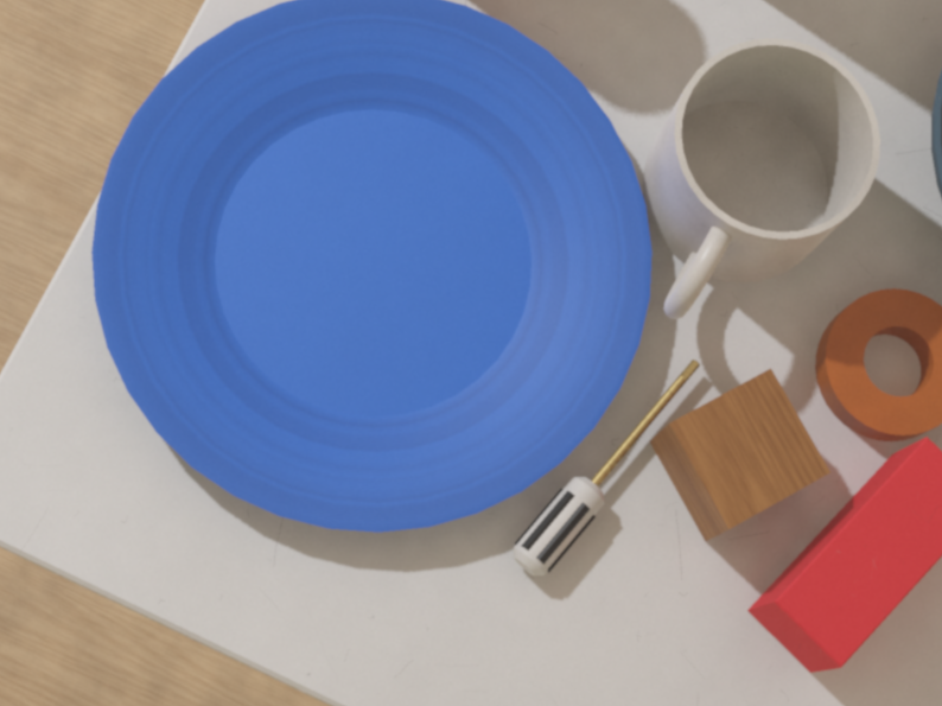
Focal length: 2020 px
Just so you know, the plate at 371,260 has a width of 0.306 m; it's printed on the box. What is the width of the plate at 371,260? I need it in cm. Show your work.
Physical span: about 30.6 cm (from the question)
So the width is 30.6 cm.
